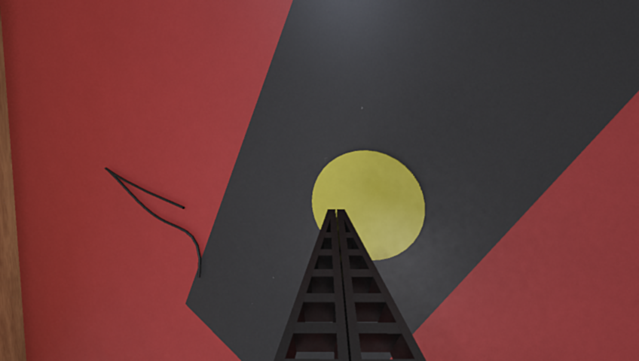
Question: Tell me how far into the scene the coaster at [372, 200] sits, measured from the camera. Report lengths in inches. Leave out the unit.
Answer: 7

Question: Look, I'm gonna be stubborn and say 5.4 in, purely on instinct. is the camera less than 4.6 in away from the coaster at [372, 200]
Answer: no

